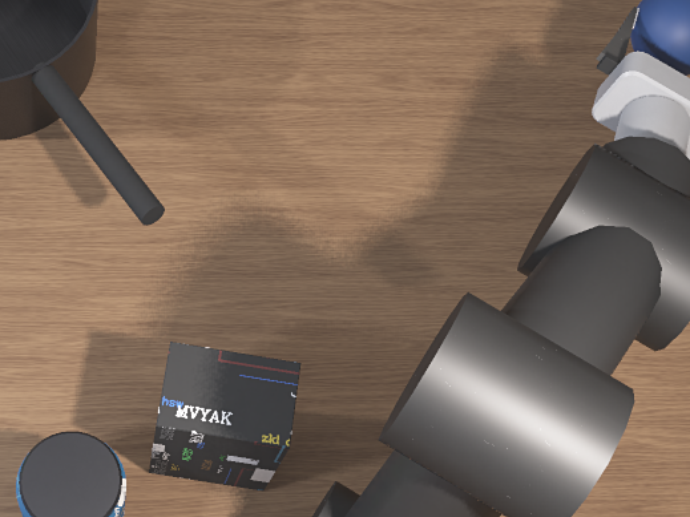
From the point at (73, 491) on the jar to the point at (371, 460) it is 11.3 inches.
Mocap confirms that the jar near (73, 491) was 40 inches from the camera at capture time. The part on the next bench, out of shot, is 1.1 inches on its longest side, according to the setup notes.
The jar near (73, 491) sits 40 inches from the camera.
